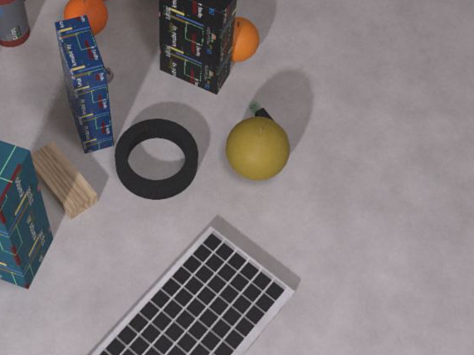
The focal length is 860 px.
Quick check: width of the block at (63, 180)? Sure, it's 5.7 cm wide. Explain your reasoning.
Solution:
Actual size = 5.7 cm (given)
Answer: 5.7 cm
